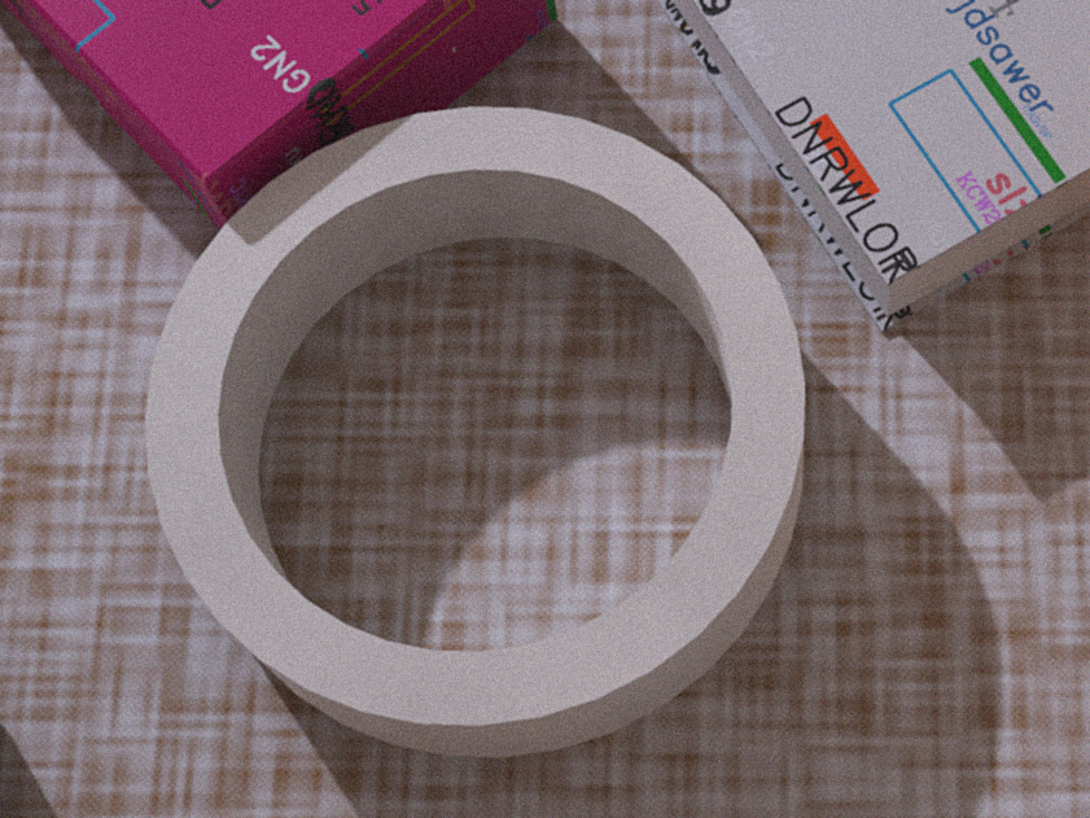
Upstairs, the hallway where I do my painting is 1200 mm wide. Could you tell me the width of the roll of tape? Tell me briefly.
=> Something like 97 mm.
